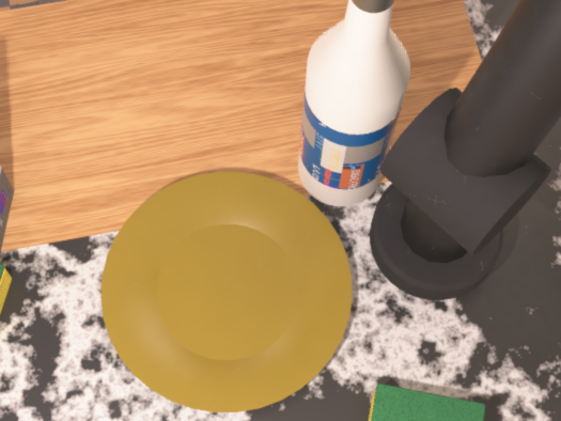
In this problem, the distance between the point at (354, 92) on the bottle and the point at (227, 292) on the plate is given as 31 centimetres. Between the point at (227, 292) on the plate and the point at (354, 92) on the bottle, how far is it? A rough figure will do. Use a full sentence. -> The 3D distance between the point at (354, 92) on the bottle and the point at (227, 292) on the plate comes to 31 centimetres.
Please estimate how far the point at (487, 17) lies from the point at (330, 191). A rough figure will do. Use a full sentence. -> As the crow flies, the point at (487, 17) to the point at (330, 191) is 33 centimetres.
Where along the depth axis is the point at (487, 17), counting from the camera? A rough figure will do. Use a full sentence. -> In camera coordinates, the point at (487, 17) has a depth of 132 centimetres.
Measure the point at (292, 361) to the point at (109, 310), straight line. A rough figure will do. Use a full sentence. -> Taking depth into account, the point at (292, 361) and the point at (109, 310) are 21 centimetres apart.
